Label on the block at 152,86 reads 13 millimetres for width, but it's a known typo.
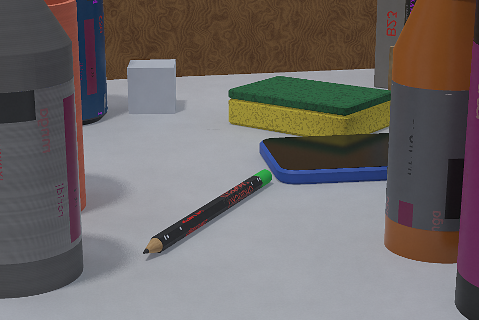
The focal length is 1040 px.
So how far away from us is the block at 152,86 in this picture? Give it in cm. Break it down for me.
Physical span ≈ 3.4 cm
Edge pixels: (128, 87), (176, 86)
Apparent span = √((176 − 128)² + (87 − 86)²) = 48 px
Distance from the camera = focal length × physical span / apparent span = 1040 × 3.4 / 48 = 73.7 cm
